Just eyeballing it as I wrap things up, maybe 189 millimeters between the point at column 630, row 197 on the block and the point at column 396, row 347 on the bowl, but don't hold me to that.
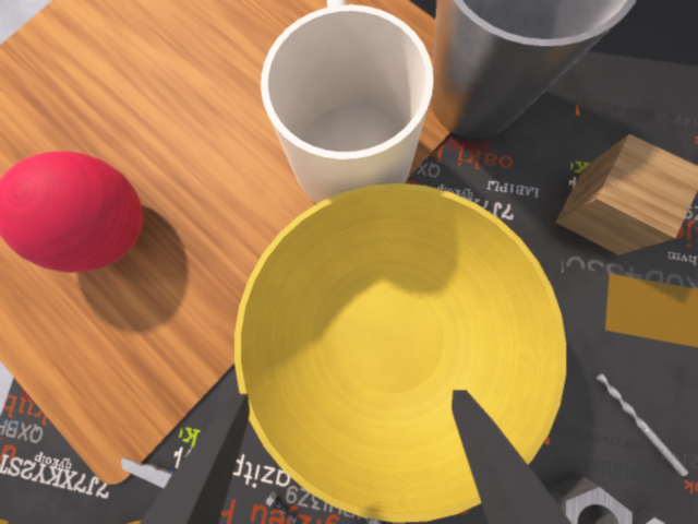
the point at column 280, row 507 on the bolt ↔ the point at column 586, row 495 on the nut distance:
160 millimeters
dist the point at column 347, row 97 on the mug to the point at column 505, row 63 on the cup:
104 millimeters
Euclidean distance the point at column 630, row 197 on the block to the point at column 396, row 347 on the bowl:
146 millimeters
